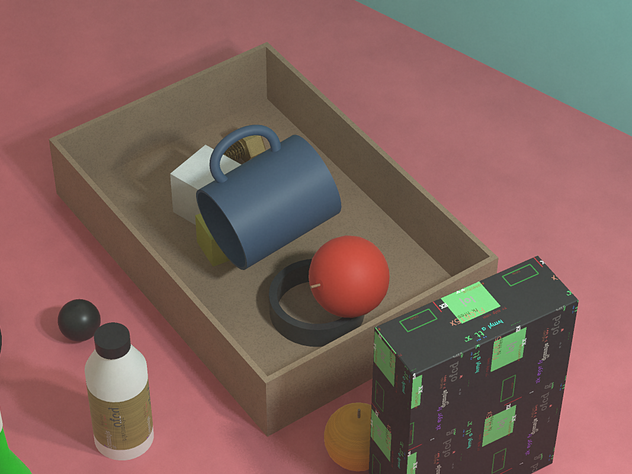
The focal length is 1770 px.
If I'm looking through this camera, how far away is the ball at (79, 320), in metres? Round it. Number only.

1.6

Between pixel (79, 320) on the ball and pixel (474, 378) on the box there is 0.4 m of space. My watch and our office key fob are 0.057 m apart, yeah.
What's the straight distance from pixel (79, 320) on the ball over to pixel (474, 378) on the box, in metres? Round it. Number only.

0.4

